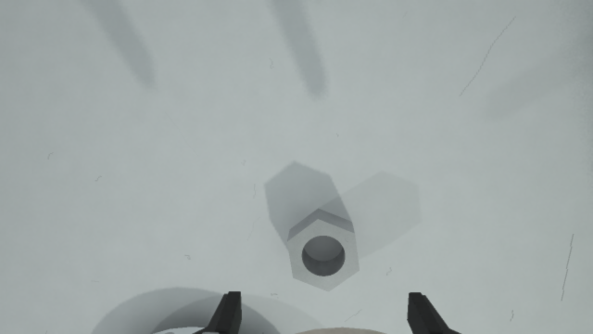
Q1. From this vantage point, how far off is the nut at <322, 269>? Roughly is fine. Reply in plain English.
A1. The depth at the nut at <322, 269> is 23 centimeters.

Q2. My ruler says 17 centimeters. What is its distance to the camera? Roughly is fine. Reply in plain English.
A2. The nut at <322, 269> has a depth from the camera of 17 centimeters.

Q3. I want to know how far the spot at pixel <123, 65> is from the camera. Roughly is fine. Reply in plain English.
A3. Measured from the camera, the spot at pixel <123, 65> is 17 centimeters away.

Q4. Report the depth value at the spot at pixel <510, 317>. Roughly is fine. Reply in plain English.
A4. The spot at pixel <510, 317> has a depth from the camera of 18 centimeters.

